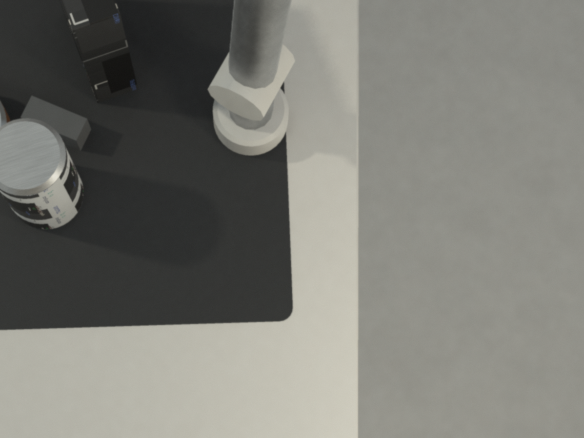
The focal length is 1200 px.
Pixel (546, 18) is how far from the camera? About 189.7 cm.
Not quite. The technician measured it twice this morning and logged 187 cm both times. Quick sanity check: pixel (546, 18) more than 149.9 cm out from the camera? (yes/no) Yes.
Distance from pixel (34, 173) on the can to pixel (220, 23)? About 26.2 cm.
